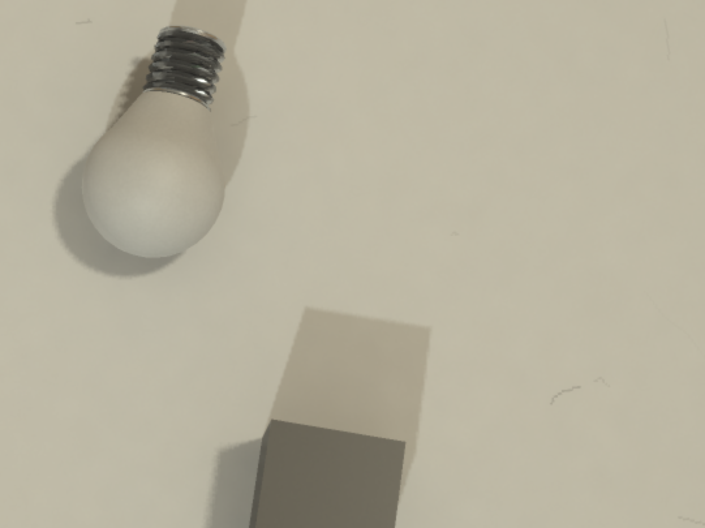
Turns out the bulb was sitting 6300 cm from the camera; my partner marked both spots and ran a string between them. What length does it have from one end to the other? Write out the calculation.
6300 cm can't be right, so I'll go by the picture.
Distance from the camera ≈ 42.4 cm
Endpoints: (153, 257), (155, 46)
Apparent size = sqrt((155 - 153)^2 + (257 - 46)^2) = 211 px
Focal length ≈ 1850 px
Physical size = distance from the camera * apparent size / focal length = 42.4 * 211 / 1850 = 4.8 cm
